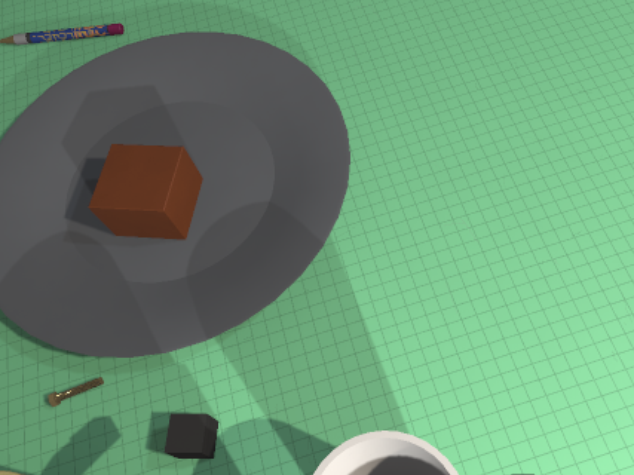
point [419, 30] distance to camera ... 478mm.
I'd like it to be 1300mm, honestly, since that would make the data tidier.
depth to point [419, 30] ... 478mm.
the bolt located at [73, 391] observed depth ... 378mm.
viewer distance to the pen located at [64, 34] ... 530mm.
